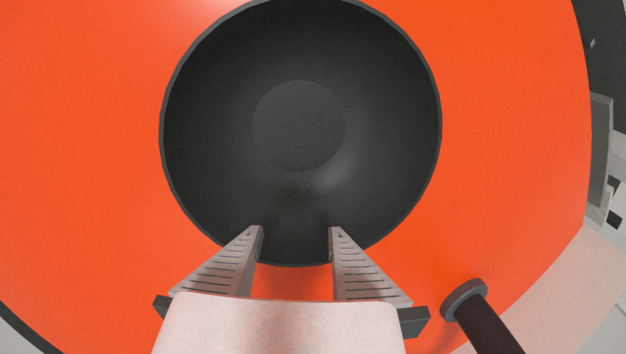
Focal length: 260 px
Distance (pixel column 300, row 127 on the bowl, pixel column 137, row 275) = 23 centimeters
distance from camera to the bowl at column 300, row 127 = 19 centimeters
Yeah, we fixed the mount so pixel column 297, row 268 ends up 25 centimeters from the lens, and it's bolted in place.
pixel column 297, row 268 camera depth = 25 centimeters
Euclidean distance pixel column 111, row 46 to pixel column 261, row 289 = 27 centimeters
